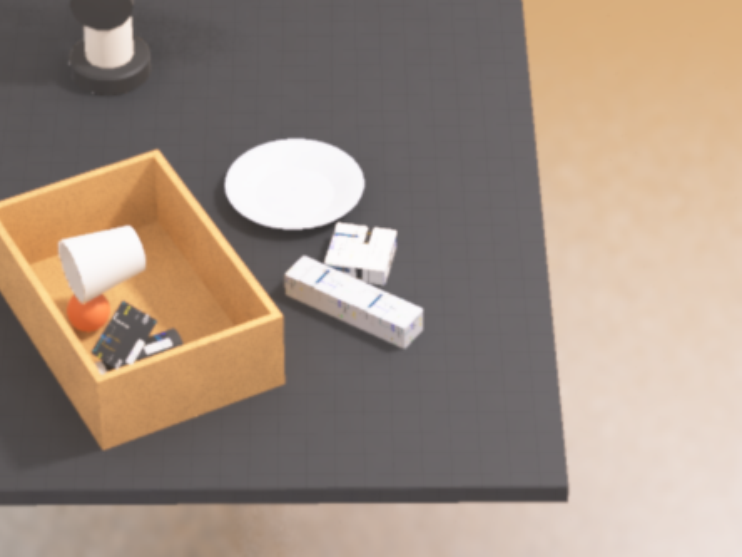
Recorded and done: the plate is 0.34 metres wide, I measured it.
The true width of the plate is 0.34 metres.
